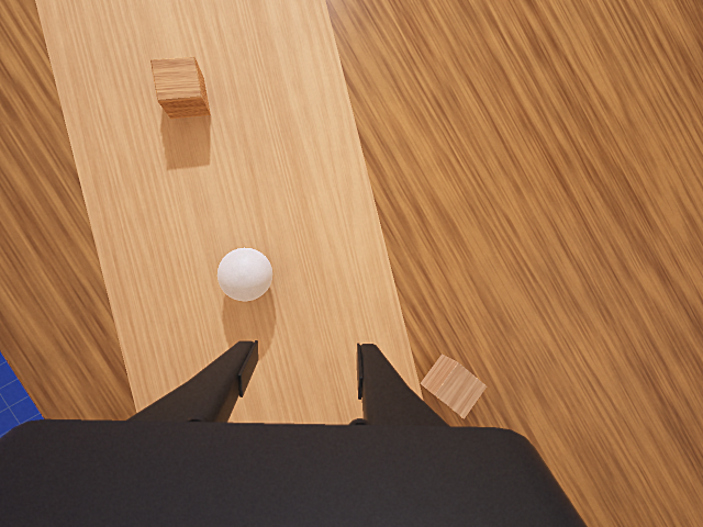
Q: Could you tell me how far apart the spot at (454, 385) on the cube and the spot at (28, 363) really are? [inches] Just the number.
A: 12.5
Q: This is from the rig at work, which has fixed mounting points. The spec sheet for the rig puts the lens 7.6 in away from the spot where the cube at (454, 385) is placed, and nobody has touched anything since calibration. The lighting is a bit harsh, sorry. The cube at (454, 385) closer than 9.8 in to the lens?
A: Yes
